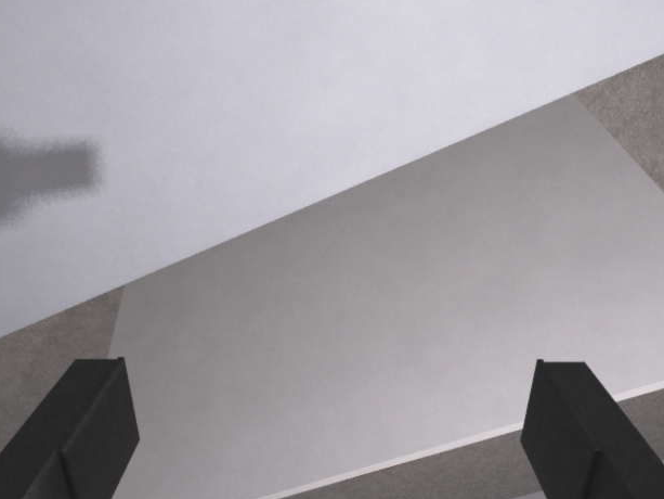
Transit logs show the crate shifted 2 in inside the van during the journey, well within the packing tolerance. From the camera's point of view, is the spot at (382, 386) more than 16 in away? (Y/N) Y
